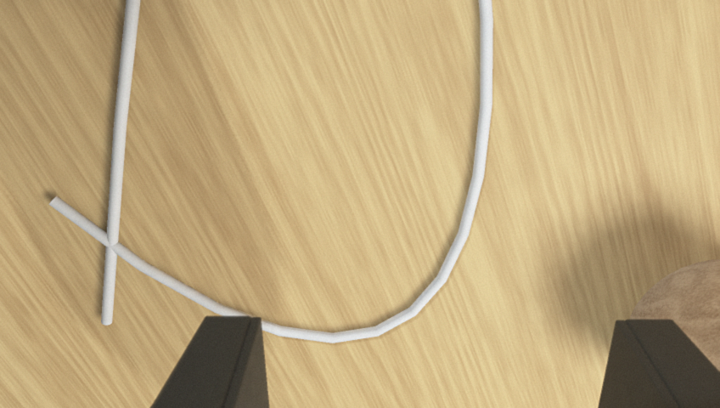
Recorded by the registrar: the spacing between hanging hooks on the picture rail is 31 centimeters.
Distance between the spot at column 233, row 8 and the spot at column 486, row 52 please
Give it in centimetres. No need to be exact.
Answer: 8
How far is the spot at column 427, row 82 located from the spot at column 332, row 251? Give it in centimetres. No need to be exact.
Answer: 7
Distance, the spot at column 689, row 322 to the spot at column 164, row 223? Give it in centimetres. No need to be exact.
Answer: 18
